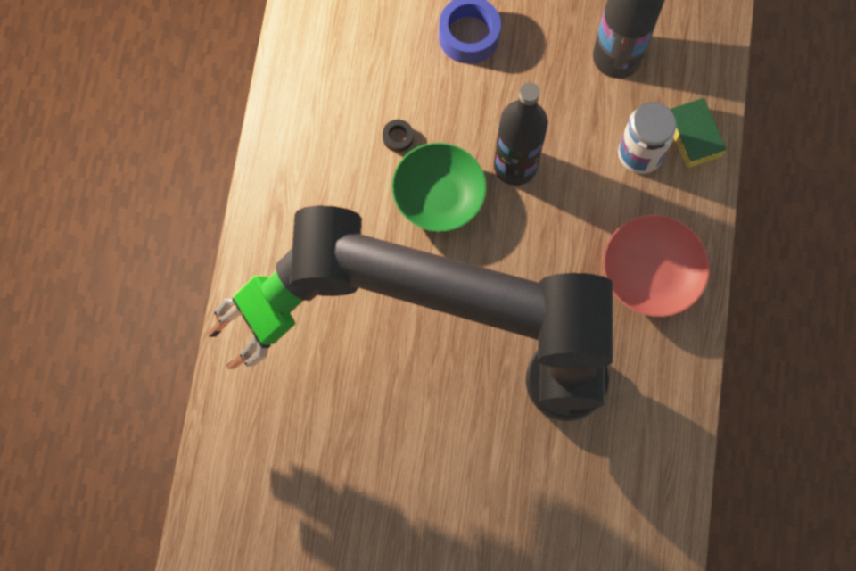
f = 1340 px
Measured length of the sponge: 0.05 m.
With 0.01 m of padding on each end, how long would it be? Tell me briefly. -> Going by the figure you gave, it's 0.07 m.
